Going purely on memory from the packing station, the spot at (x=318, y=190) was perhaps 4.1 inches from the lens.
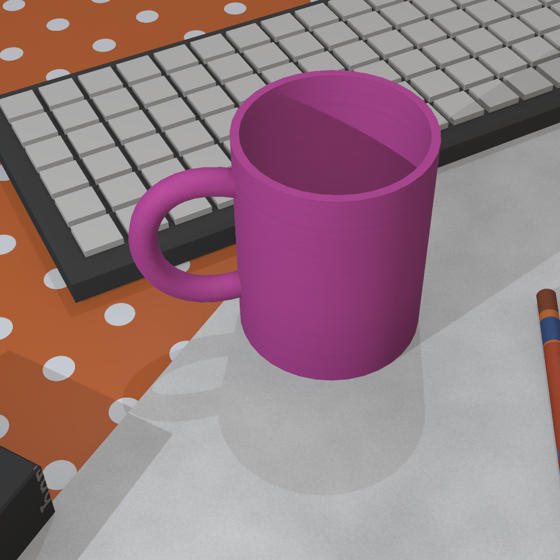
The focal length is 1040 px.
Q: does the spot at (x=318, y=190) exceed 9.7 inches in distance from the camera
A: yep
